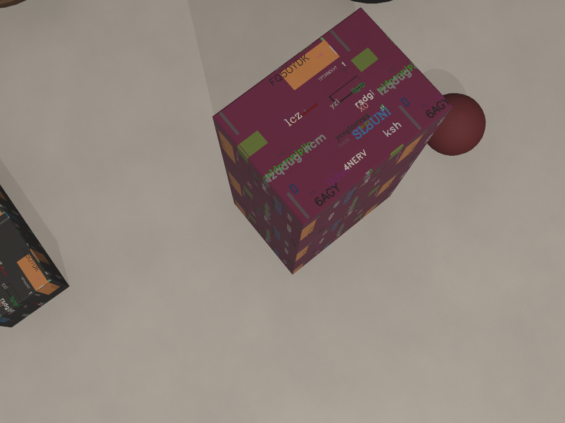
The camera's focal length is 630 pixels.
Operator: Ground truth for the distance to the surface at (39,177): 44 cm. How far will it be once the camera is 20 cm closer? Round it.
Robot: 24 cm
